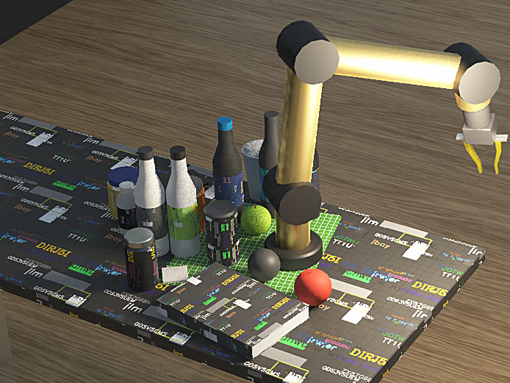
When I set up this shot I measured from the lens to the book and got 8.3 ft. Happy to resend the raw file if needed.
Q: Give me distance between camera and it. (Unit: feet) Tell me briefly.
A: Based on your figure, 8.3 ft.
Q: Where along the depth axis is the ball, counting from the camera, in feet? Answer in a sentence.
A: It's 8.6 ft away.
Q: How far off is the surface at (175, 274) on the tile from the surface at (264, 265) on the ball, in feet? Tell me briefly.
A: Straight line: 0.6 ft.
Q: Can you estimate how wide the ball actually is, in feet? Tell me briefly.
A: 0.2 ft wide.
